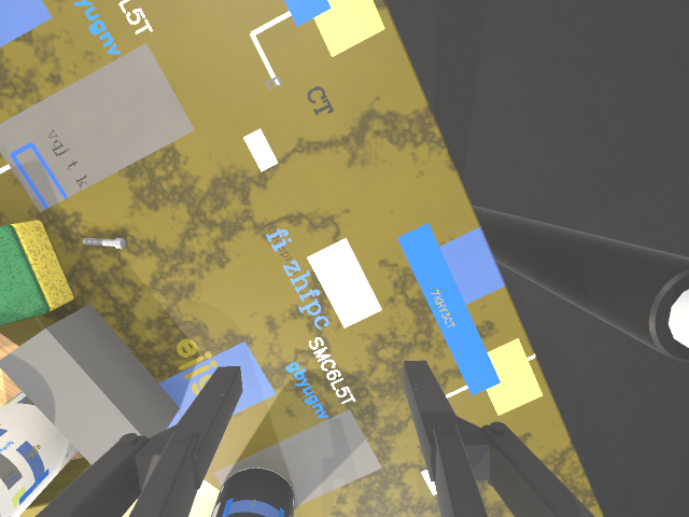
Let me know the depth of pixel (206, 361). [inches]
approximately 14.4 inches
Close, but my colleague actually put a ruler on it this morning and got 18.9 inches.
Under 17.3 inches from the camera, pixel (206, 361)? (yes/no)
no
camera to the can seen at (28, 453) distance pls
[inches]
approximately 15.7 inches
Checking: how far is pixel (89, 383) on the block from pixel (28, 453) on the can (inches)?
approximately 3.5 inches
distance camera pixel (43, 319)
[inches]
approximately 18.3 inches
